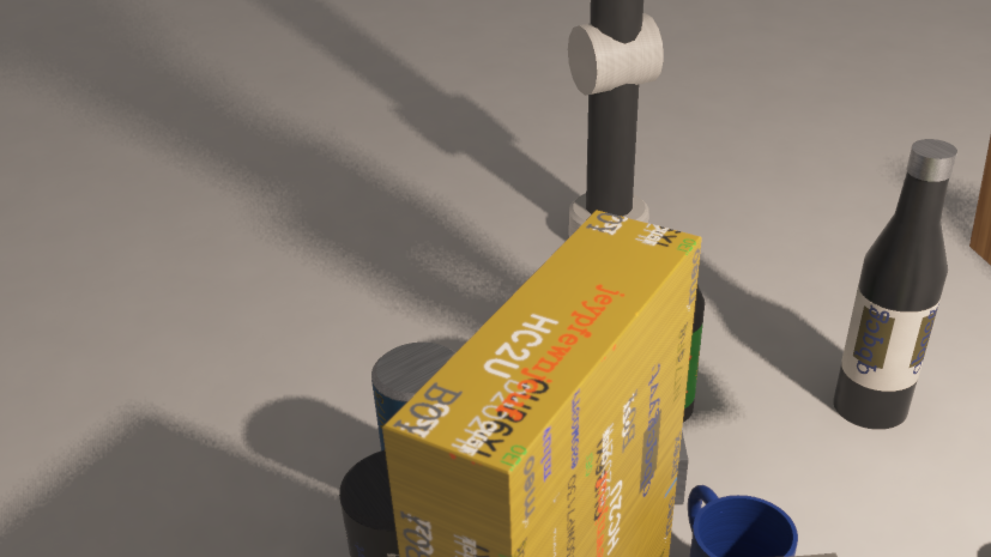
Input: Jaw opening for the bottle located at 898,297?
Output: 59 mm.
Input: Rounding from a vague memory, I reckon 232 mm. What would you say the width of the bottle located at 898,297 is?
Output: 59 mm.
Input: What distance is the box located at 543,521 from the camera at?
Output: 450 mm.
